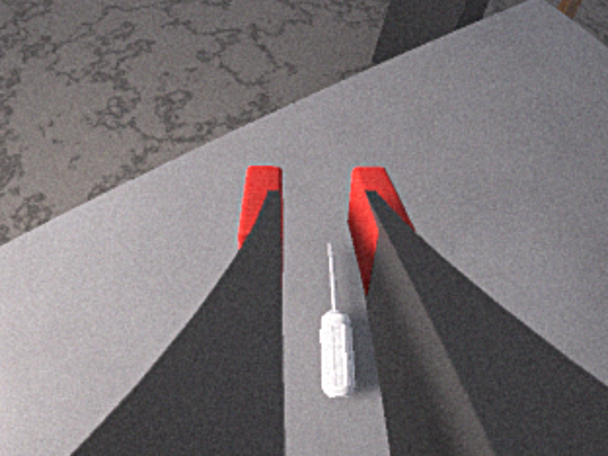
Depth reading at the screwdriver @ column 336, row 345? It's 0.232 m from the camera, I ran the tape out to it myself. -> 0.232 m.
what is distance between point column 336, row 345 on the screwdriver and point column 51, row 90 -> Straight line: 1.522 m.
